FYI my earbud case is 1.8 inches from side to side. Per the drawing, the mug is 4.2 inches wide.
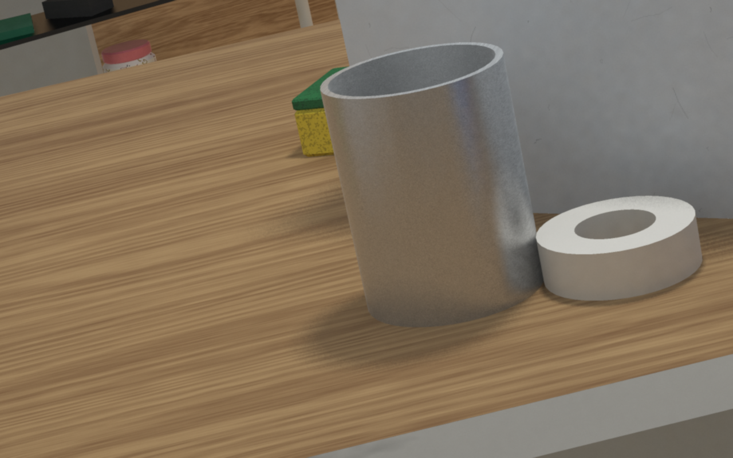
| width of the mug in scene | 4.2 inches. |
